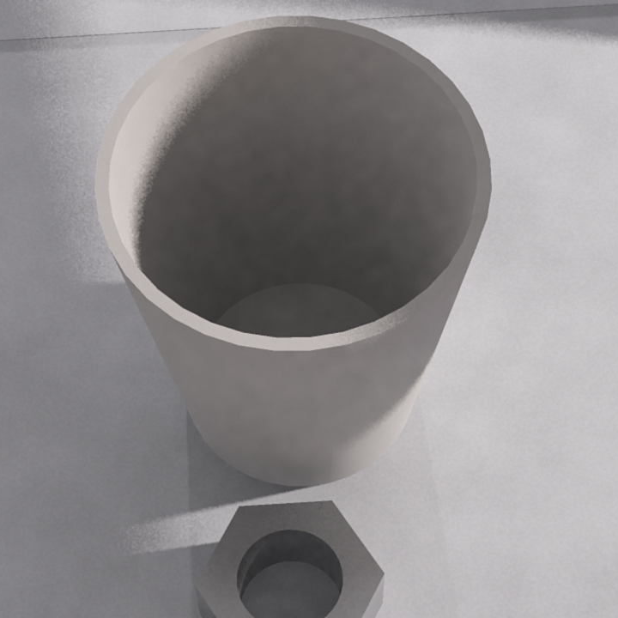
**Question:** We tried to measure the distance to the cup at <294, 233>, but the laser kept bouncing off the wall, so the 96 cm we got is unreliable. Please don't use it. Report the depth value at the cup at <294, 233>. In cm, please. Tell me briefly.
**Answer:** Somewhere near 49 cm.

